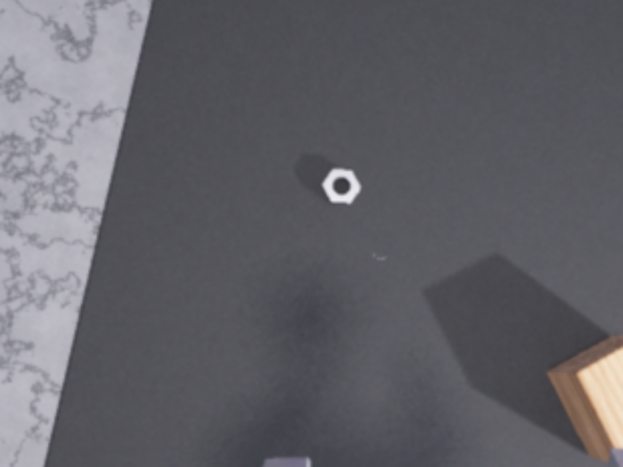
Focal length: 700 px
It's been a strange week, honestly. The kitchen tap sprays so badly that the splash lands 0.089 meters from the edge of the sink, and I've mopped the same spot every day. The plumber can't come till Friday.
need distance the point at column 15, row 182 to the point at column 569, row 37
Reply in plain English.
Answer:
Close to 0.838 meters.
